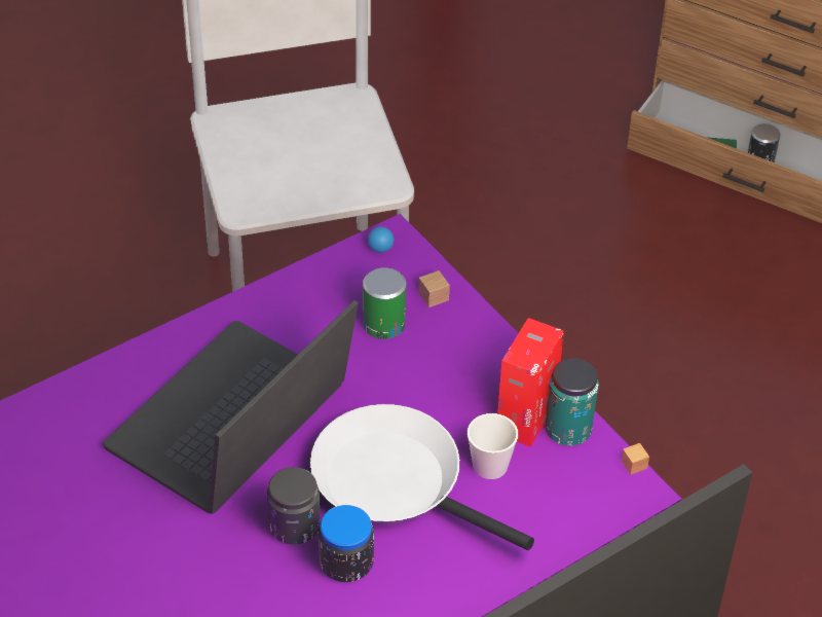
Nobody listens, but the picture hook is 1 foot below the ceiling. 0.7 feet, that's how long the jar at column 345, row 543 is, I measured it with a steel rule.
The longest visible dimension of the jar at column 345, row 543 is 0.7 feet.
